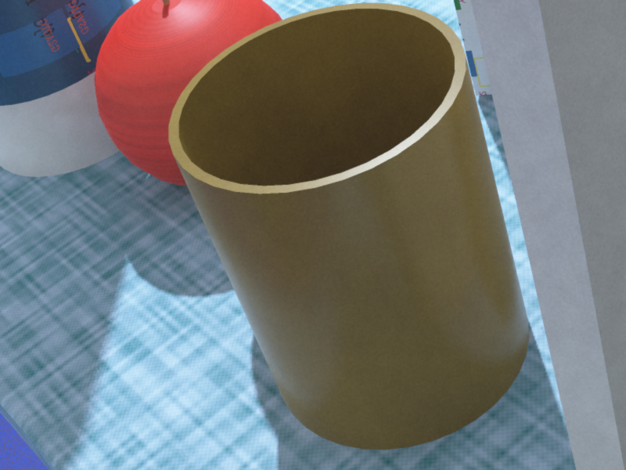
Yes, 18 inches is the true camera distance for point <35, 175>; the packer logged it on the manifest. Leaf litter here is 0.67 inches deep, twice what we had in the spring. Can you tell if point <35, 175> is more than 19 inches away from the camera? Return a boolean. false
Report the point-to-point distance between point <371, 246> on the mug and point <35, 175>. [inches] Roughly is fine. Straight-line distance, point <371, 246> on the mug to point <35, 175>: 9 inches.
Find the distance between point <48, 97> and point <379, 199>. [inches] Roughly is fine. As the crow flies, point <48, 97> to point <379, 199> is 8 inches.
